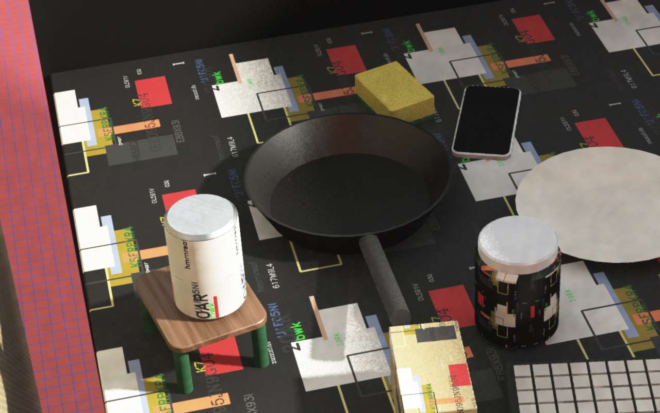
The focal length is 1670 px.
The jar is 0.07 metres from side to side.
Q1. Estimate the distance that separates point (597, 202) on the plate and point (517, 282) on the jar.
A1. roughly 0.23 metres

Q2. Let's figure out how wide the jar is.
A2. 0.07 metres

